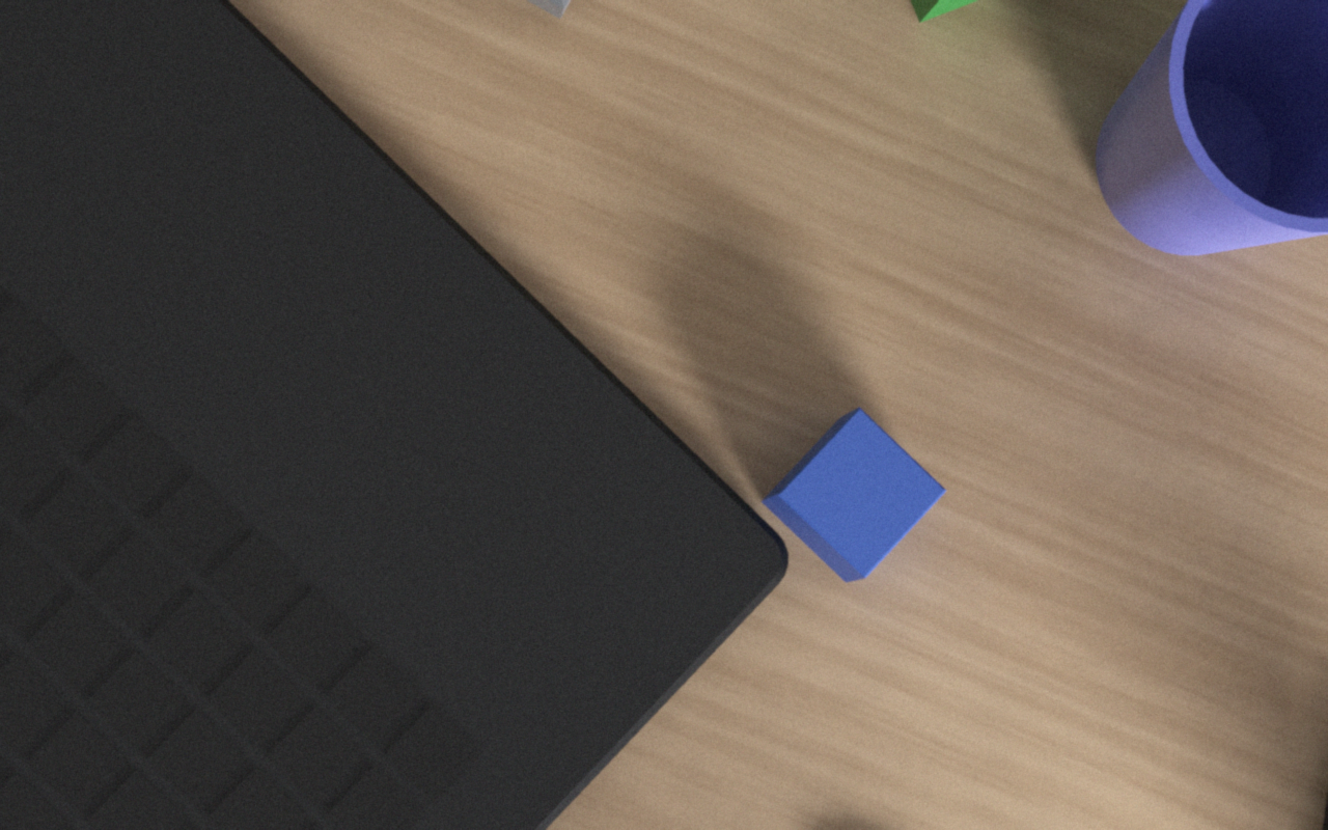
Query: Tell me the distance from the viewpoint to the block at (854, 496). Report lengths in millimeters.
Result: 725
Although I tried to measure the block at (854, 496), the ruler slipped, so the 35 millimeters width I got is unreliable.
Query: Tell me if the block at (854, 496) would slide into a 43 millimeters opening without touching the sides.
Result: Yep.
